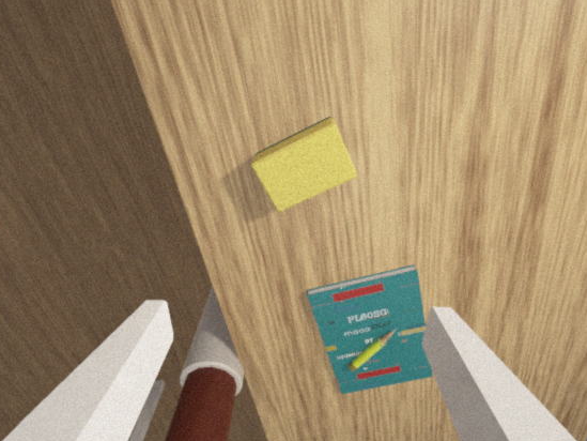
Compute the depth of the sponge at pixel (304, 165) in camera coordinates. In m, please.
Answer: 0.298 meters
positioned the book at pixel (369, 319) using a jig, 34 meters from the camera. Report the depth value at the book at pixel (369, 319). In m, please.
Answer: It looks closer to 0.422 meters, so I'd double-check that 34 meters.
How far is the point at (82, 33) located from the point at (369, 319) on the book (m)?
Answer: 1.088 meters
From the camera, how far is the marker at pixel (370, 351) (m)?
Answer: 0.435 meters
